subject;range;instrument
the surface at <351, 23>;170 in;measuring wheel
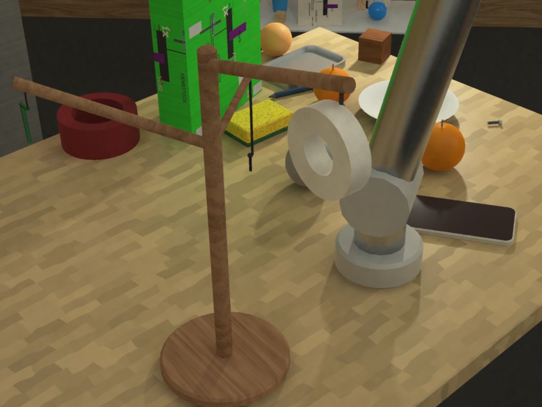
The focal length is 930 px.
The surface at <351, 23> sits 170 in from the camera.
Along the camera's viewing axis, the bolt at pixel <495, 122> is 71.1 in out.
